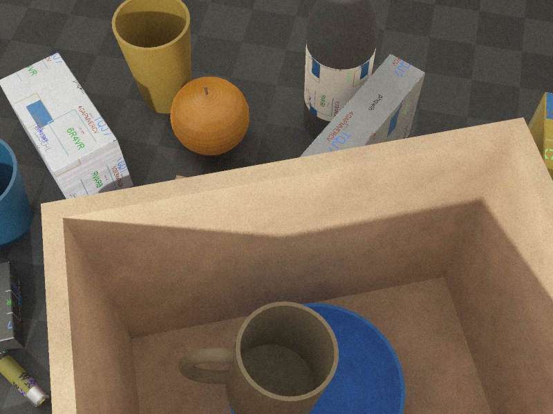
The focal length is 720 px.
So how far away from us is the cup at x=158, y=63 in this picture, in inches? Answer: 25.6 inches.
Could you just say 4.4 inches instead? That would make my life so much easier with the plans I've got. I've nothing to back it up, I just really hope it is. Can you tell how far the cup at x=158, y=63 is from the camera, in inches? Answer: 25.6 inches.
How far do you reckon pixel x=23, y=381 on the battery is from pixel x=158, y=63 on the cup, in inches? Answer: 11.6 inches.
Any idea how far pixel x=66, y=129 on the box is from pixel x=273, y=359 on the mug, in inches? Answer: 10.5 inches.
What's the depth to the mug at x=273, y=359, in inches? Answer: 21.8 inches.
